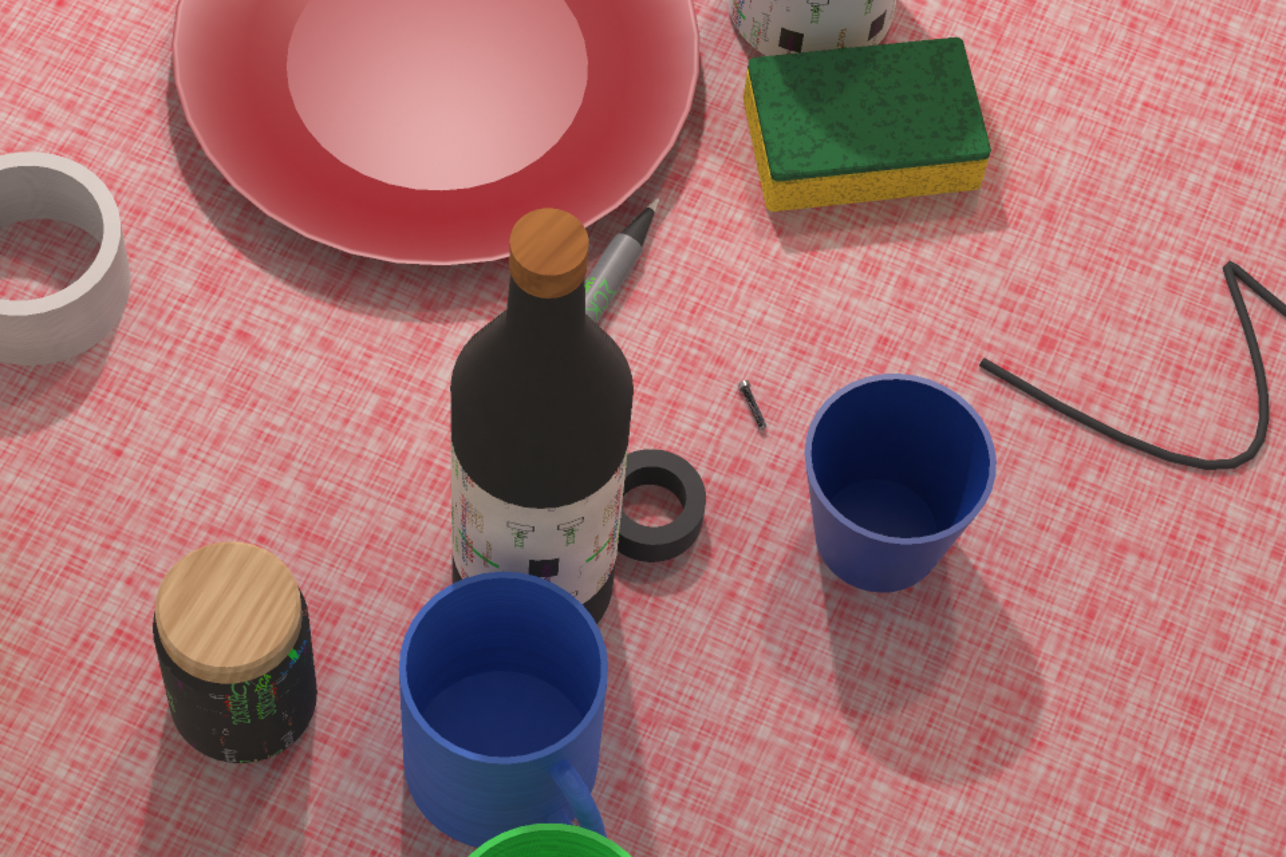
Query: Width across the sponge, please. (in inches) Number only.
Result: 3.1
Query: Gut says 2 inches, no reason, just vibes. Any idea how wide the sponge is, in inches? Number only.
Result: 3.1
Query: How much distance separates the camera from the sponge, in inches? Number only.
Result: 57.4
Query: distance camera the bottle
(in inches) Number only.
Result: 46.1
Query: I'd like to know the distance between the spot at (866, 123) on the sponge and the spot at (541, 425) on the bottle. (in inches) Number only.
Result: 14.1
